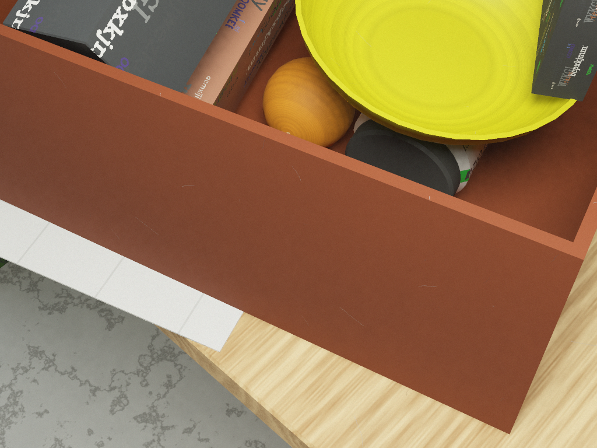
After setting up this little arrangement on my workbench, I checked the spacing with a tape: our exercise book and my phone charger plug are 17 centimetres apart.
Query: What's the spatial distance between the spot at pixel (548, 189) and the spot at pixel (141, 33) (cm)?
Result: 28.2
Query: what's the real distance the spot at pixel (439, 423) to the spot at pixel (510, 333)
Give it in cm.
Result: 10.2
